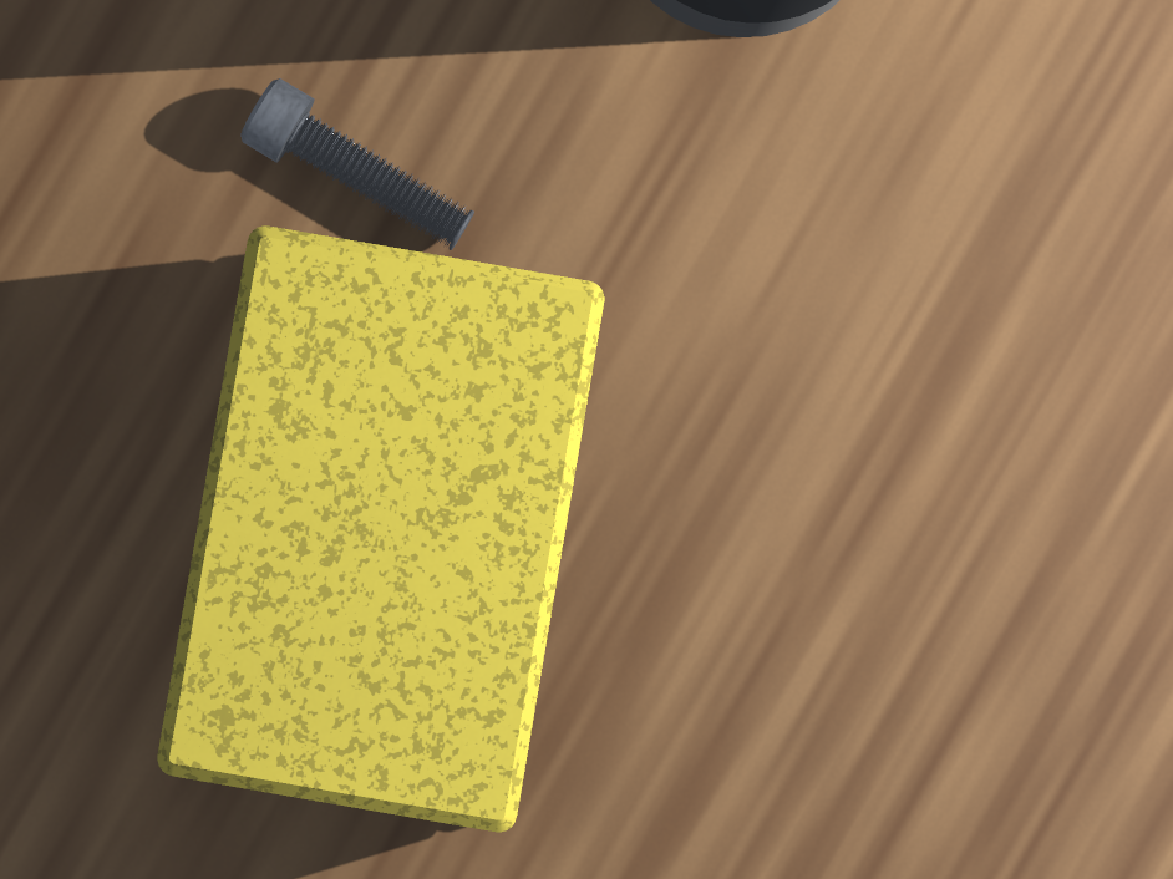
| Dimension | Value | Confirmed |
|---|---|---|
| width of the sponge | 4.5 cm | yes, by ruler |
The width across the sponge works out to 4.5 cm.
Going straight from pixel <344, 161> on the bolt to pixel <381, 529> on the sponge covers 5.6 cm.
